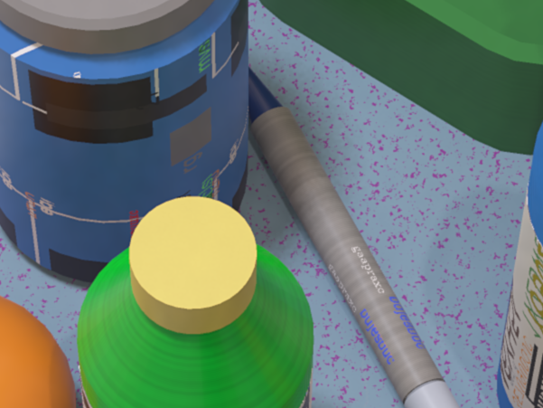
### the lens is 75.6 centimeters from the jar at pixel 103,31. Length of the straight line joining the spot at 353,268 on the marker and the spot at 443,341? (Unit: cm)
3.3 cm

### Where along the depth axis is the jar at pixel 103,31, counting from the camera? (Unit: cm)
75.6 cm

